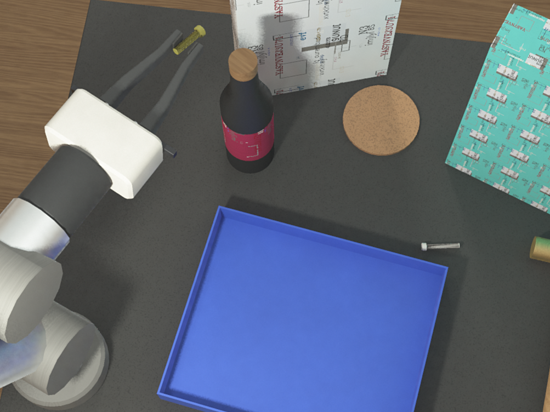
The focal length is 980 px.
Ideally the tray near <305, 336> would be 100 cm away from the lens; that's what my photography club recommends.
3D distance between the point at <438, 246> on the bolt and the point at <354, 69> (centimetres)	24.7
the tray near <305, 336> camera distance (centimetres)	113.8
